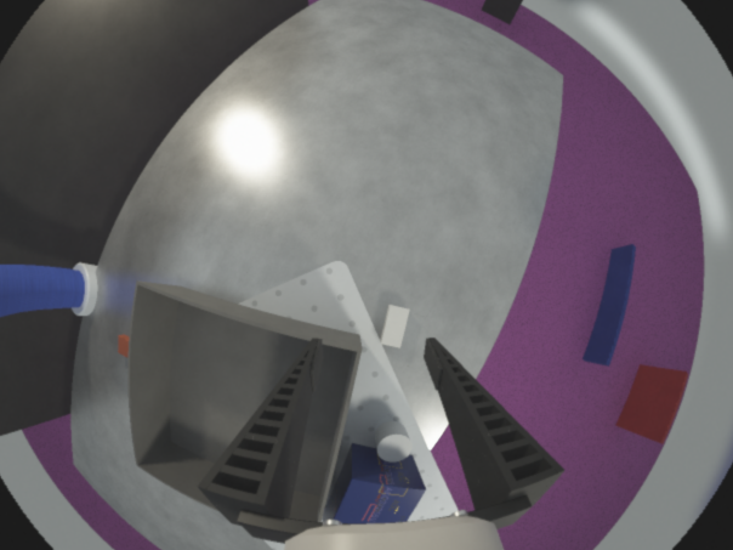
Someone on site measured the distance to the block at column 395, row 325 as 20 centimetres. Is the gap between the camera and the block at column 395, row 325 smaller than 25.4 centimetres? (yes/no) Yes
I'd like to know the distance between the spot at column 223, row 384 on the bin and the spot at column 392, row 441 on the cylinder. 15.3 centimetres
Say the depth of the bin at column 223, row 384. 19.4 centimetres
